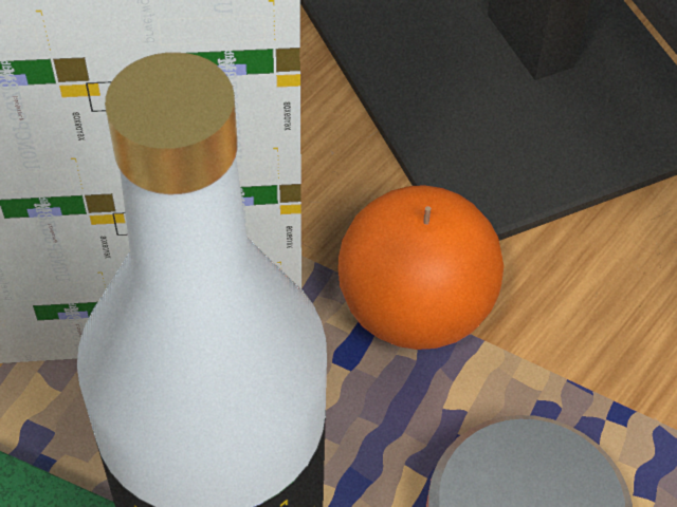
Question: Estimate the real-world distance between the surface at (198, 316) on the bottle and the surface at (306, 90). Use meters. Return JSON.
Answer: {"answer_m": 0.378}

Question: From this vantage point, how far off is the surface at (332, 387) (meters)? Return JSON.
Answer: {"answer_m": 0.598}

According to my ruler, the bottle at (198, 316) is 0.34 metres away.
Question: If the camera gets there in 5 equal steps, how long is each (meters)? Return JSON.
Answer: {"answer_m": 0.068}

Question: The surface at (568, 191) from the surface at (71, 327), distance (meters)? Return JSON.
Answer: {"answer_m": 0.256}

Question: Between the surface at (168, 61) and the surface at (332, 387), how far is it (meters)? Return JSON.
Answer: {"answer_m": 0.312}

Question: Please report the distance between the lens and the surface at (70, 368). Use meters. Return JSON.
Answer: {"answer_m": 0.595}

